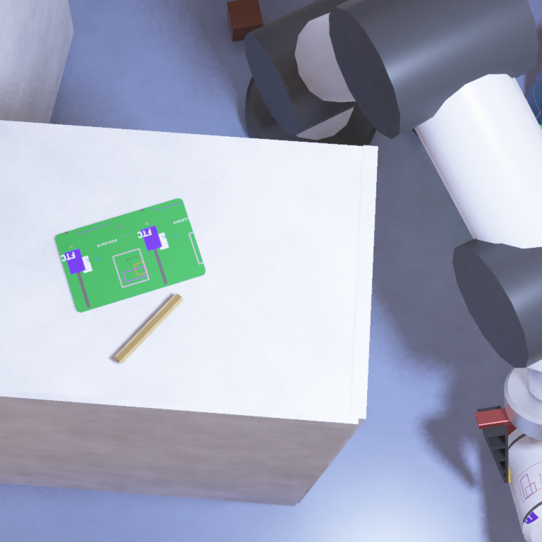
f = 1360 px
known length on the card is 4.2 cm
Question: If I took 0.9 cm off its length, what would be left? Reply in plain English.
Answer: Going by the figure you gave, it's 3.3 cm.

